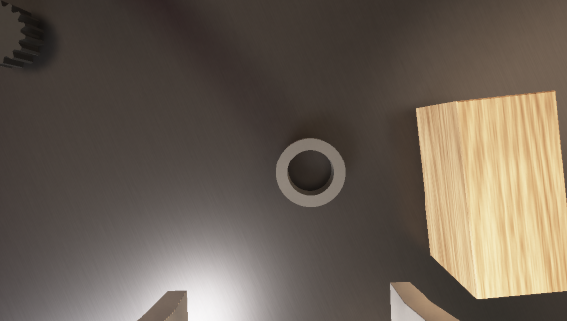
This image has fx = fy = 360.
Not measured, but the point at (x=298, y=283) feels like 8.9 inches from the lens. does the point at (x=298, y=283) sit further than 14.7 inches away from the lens no
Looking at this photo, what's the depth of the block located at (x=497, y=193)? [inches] 7.7 inches
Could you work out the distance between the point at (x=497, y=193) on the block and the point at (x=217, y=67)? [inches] 7.8 inches
